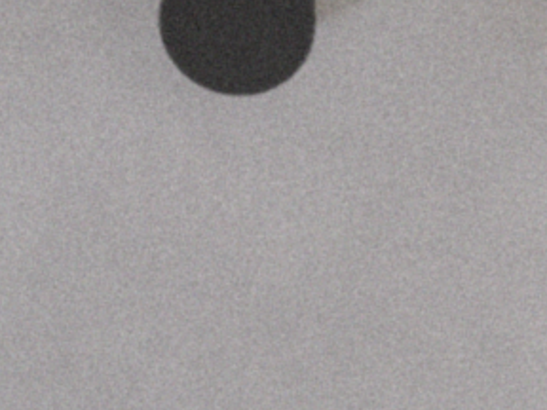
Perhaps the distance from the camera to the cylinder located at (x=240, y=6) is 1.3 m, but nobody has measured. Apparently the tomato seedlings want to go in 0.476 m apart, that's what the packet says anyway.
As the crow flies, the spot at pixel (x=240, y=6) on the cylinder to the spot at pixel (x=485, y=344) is 0.097 m.
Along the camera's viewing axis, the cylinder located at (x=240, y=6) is 0.165 m out.
